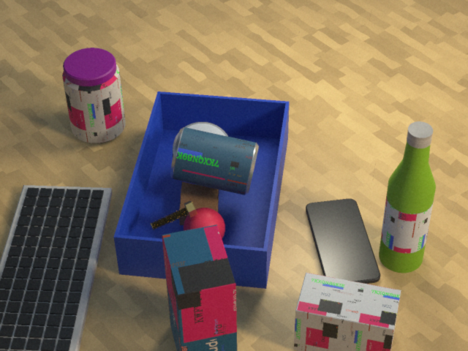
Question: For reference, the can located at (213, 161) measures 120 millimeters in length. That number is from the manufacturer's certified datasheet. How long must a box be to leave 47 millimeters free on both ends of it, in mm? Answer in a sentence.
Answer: It works out to 214 millimeters.

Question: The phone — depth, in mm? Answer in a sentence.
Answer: It's 1514 millimeters away.

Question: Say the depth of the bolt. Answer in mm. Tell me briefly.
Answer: Depth: 1470 millimeters.

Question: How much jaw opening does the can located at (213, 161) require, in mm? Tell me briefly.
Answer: 80 millimeters

